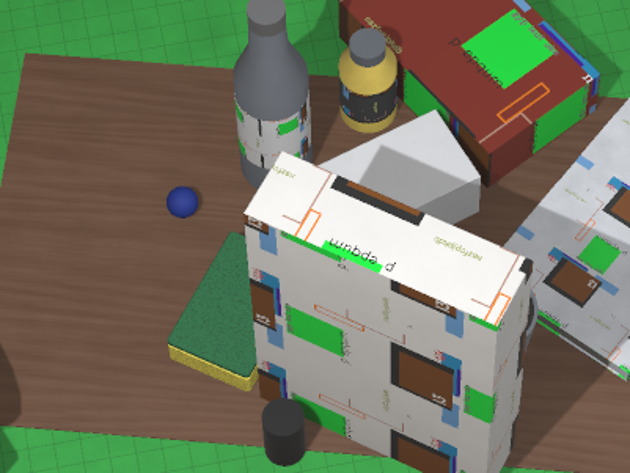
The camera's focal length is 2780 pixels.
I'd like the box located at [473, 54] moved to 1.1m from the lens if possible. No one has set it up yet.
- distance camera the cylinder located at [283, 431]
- 2.15m.
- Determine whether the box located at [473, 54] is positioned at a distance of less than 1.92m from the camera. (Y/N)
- N.
